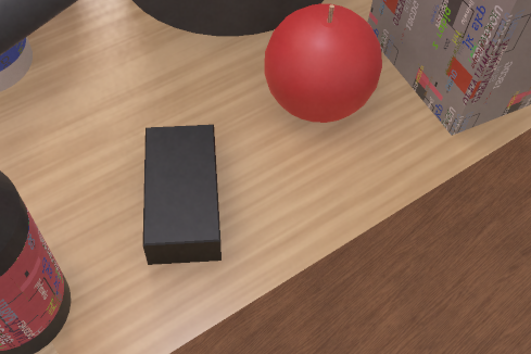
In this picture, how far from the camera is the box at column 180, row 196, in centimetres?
31
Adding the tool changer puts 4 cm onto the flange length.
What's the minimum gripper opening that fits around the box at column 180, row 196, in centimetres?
4
